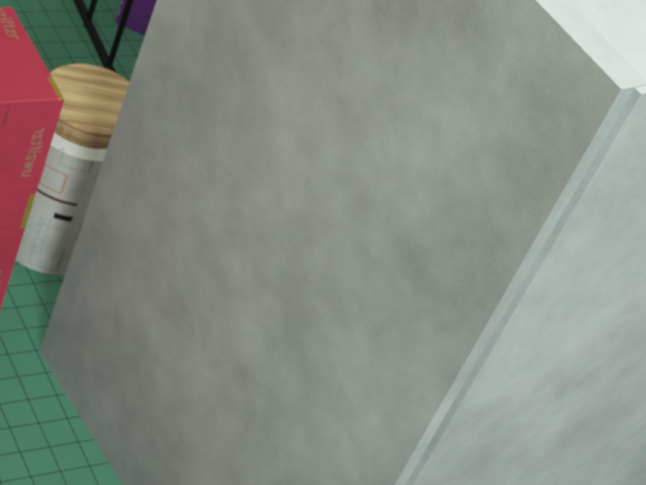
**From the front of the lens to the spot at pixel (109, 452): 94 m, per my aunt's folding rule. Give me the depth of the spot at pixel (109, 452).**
That 94 m doesn't fit this picture. I'd estimate 93.8 cm.

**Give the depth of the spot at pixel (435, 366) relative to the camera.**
That's 70.3 cm.

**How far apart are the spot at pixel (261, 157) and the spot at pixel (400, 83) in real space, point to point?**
I'd say 10.8 cm.

